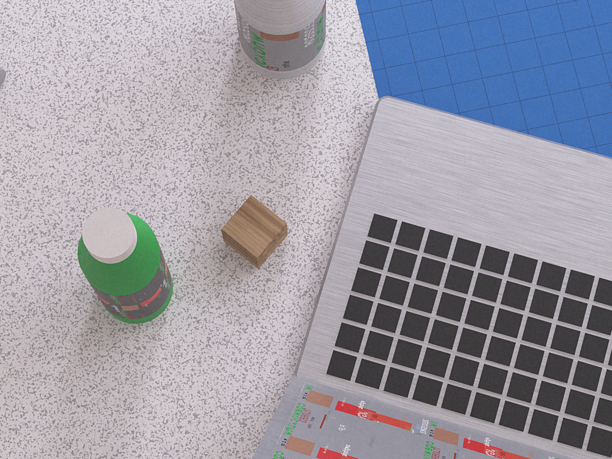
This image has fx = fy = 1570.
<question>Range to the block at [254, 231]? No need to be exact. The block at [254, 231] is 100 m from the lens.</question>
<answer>It looks closer to 101 cm, so I'd double-check that 100 m.</answer>
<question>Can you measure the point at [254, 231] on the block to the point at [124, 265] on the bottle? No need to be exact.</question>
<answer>approx. 12 cm</answer>
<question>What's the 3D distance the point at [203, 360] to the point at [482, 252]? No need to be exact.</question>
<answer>approx. 19 cm</answer>
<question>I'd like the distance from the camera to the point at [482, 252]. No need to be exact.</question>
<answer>approx. 102 cm</answer>
